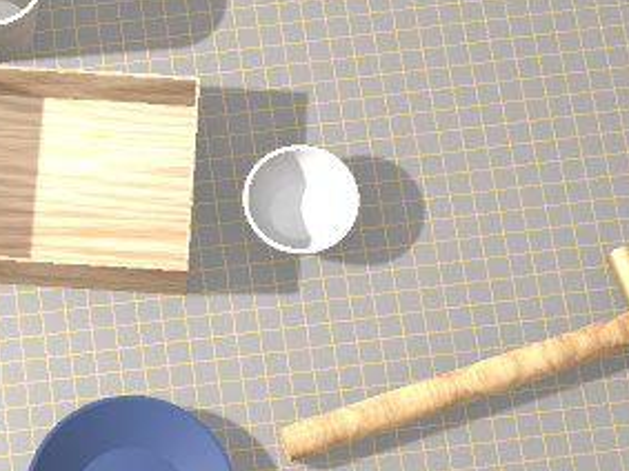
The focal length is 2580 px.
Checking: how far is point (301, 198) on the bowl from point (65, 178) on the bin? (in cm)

About 17 cm.

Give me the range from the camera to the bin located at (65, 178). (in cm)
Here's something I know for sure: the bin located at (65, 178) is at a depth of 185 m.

185 m can't be right. It looks like about 185 cm.

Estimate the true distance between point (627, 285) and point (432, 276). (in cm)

About 14 cm.

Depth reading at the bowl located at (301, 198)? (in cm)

About 185 cm.

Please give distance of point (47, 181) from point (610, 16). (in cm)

About 43 cm.

